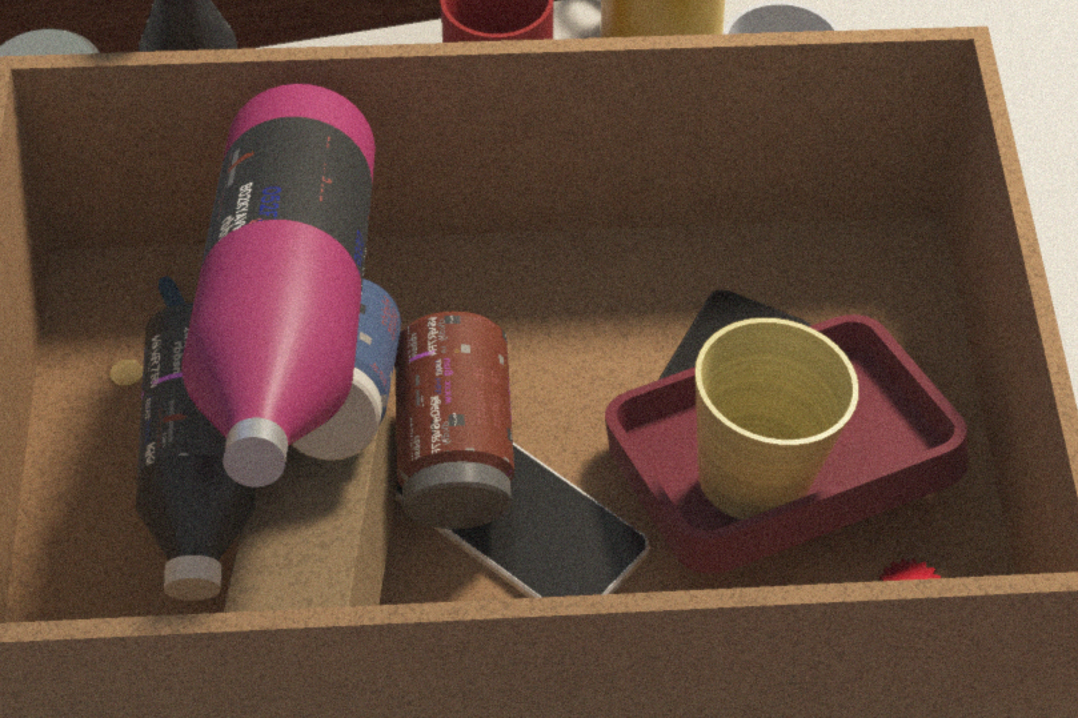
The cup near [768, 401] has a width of 9 cm.
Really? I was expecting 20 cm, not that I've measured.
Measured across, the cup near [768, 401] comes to 9 cm.
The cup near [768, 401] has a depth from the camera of 145 cm.
